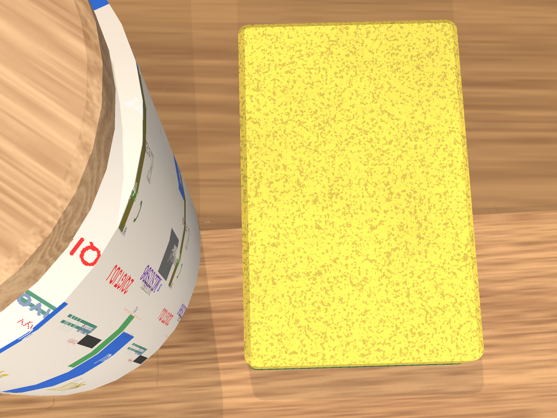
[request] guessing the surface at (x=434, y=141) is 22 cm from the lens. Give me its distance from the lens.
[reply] approximately 25.4 cm
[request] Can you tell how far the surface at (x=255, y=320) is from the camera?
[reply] approximately 24.1 cm
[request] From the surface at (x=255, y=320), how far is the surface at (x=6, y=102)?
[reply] approximately 12.7 cm
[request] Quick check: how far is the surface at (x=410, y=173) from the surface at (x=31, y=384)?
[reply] approximately 12.4 cm
